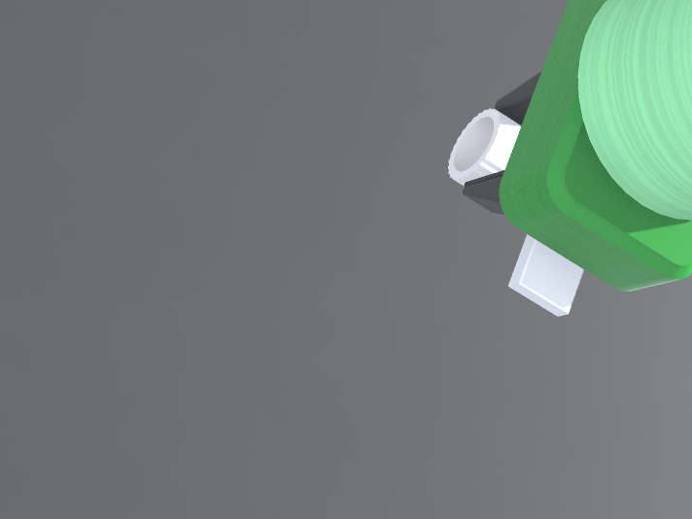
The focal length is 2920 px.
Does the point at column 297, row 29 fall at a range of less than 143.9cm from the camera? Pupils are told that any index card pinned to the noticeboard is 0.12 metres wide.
yes

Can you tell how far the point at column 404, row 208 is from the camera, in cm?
120.3cm

